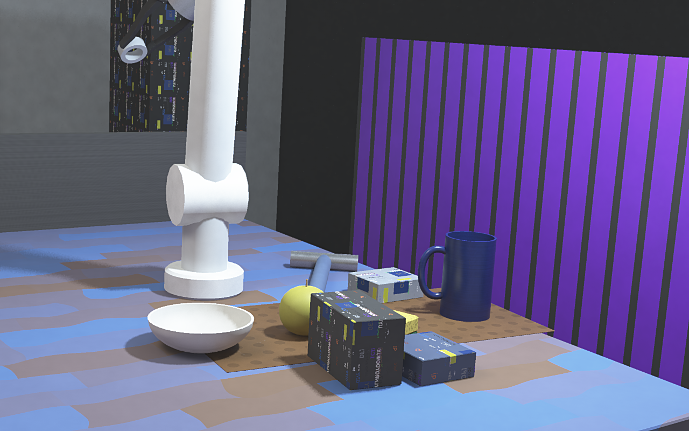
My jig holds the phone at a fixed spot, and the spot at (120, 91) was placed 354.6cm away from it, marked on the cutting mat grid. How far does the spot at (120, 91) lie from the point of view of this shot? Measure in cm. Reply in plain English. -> The spot at (120, 91) is at a depth of 354.6cm.
